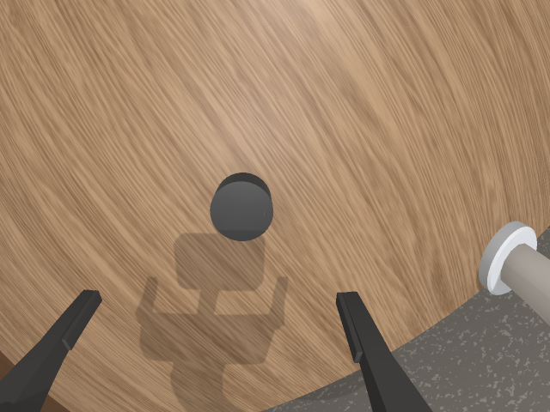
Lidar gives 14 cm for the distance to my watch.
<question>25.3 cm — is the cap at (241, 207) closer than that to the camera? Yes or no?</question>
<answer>Yes.</answer>
